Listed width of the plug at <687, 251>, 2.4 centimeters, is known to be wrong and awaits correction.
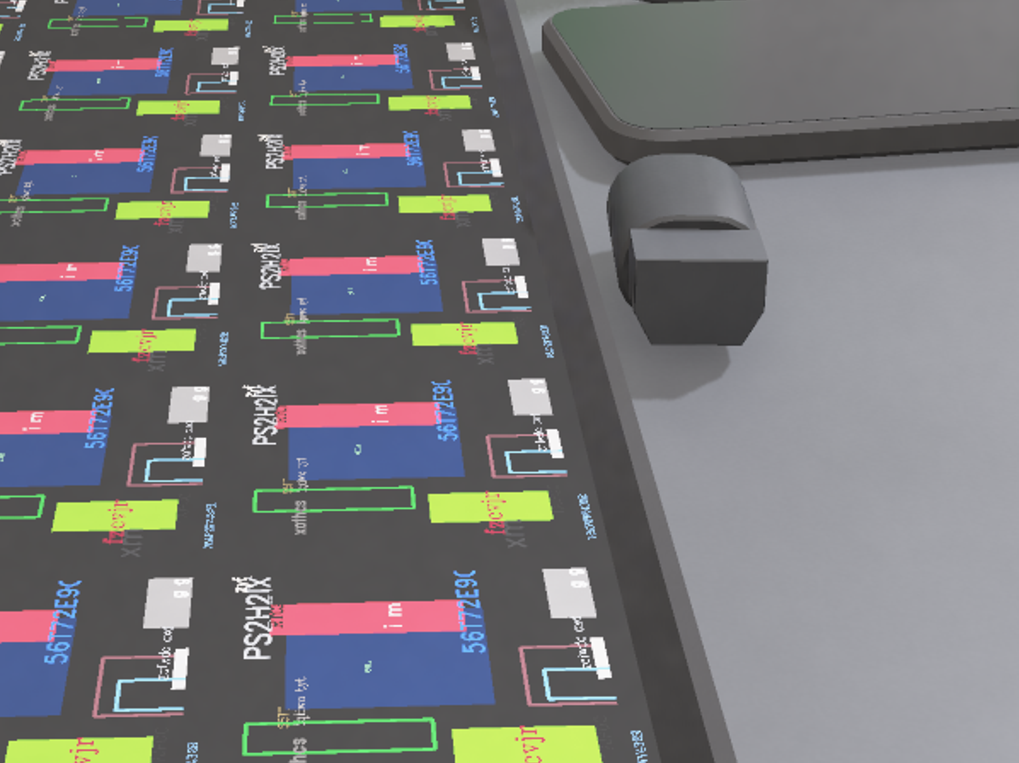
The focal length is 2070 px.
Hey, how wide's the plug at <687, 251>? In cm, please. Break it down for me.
Depth: about 32.2 cm
Opposite edges: (614, 250), (764, 250)
Span in pixels = 764 - 614 = 150 px
Real span = depth * span in pixels / focal length = 32.2 * 150 / 2070 = 2.3 cm
